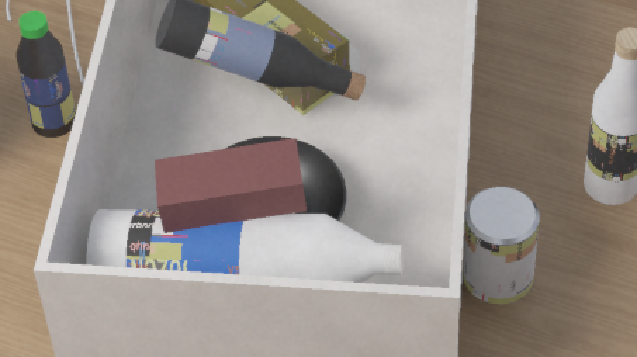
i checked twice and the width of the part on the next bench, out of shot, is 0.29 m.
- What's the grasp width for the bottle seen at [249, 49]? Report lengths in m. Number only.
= 0.06
